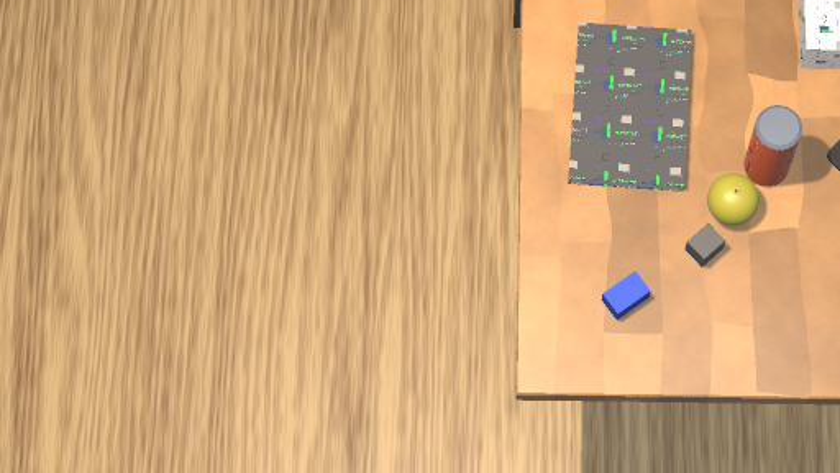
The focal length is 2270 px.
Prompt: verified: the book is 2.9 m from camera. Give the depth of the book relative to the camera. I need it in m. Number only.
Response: 2.9

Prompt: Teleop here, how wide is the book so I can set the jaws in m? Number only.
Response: 0.14

